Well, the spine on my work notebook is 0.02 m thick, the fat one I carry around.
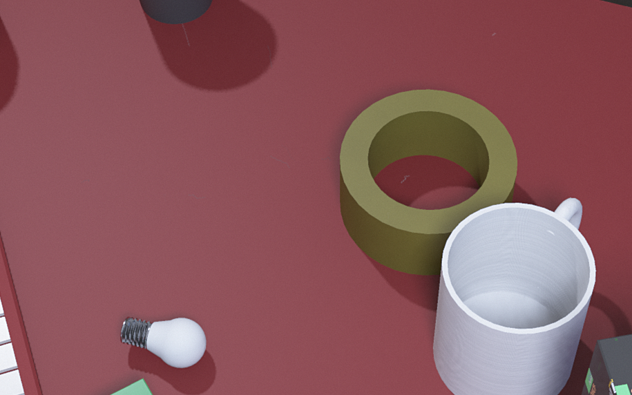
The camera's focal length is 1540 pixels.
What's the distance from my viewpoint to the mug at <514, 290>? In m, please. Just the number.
0.951
